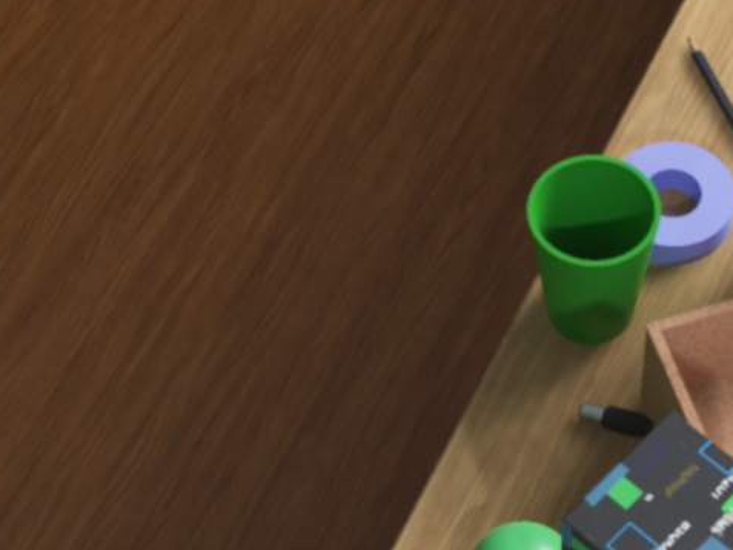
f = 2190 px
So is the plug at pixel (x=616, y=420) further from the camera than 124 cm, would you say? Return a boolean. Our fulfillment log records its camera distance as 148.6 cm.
True

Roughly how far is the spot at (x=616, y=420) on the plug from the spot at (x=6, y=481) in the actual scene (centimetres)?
It comes to 129.6 cm.

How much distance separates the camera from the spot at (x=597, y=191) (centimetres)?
Depth: 149.5 cm.

